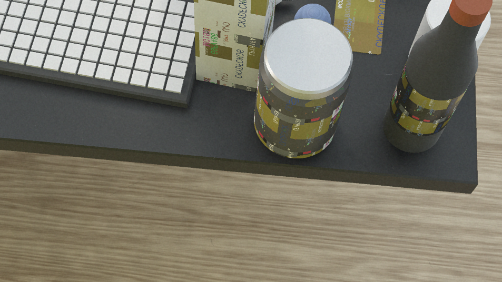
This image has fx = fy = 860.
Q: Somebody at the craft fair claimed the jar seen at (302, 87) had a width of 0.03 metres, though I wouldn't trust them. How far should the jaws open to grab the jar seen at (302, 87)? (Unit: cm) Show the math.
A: Depth ≈ 78.3 cm
Edge pixels: (257, 83), (347, 92)
Size in pixels = √((347 - 257)² + (92 - 83)²) = 90 px
Actual size = depth · size in pixels / focal length = 78.3 · 90 / 860 = 8.2 cm
